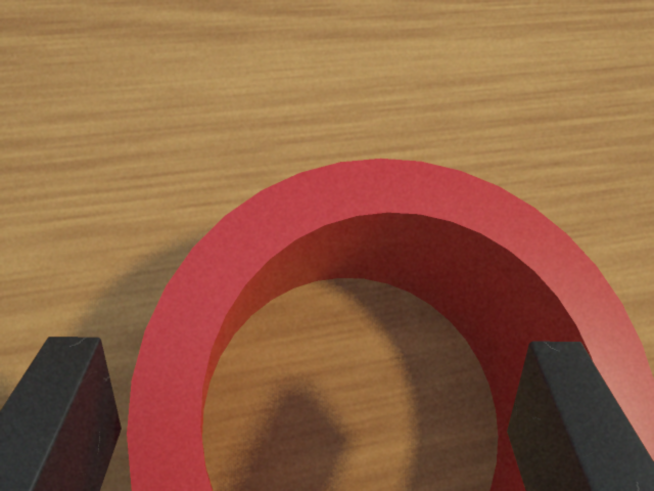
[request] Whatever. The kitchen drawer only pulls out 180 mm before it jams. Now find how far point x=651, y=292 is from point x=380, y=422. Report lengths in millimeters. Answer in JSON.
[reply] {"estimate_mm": 92}
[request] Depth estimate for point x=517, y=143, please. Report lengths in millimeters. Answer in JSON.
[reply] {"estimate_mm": 194}
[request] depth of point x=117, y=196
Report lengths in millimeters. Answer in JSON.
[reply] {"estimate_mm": 166}
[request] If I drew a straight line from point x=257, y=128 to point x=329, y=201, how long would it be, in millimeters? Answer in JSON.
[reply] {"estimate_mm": 65}
